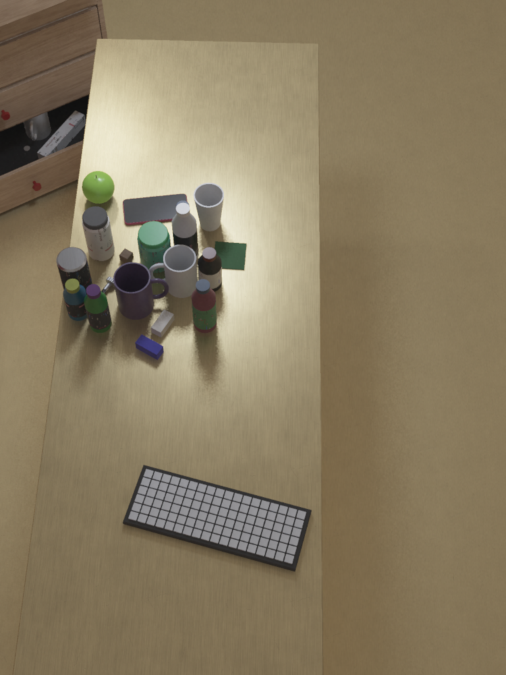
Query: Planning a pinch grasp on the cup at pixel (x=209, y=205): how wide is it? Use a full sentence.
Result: For the cup at pixel (x=209, y=205), the width is 0.06 metres.
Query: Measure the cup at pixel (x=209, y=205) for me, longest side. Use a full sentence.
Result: The true length of the cup at pixel (x=209, y=205), not its pixel size, is 0.11 metres.
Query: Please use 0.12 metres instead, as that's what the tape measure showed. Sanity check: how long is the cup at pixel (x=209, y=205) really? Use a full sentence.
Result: Along its longest axis, the cup at pixel (x=209, y=205) measures 0.12 metres.
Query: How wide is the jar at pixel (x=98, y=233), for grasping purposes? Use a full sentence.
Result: For the jar at pixel (x=98, y=233), the width is 0.06 metres.
